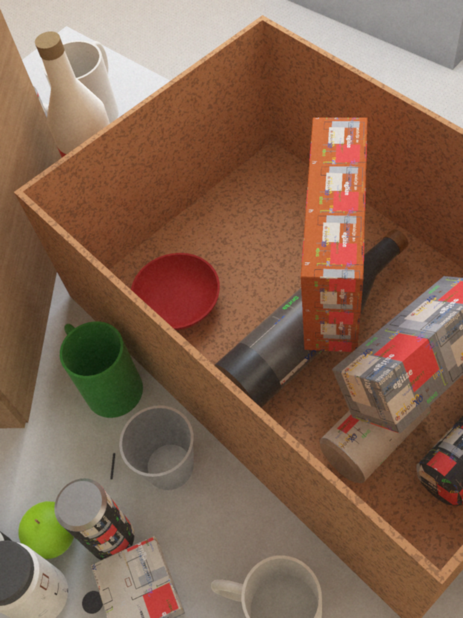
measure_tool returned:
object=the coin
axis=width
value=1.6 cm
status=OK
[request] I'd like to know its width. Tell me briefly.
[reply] 1.6 cm, going by the figure you gave.
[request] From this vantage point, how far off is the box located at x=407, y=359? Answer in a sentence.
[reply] It's 53.2 cm away.
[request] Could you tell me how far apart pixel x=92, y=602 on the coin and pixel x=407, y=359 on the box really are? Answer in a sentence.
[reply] It comes to 31.1 cm.
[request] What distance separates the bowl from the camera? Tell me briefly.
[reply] 72.3 cm.
